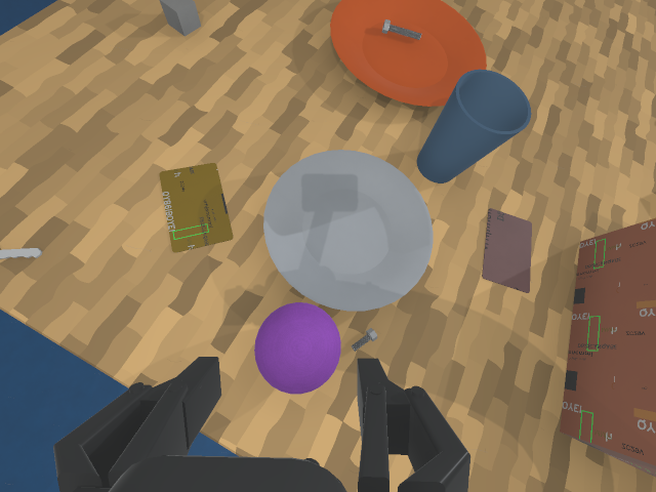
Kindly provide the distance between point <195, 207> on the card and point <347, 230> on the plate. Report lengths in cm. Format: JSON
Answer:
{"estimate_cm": 14.9}
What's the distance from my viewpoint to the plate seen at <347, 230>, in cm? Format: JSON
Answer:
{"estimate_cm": 27.5}
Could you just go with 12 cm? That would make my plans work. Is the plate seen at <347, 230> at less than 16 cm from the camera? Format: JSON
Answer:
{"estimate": false}
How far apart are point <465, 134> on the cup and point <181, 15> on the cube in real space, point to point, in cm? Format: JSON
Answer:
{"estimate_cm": 33.4}
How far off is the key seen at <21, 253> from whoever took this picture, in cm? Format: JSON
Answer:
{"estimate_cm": 22.7}
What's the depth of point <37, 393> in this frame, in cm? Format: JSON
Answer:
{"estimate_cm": 86.9}
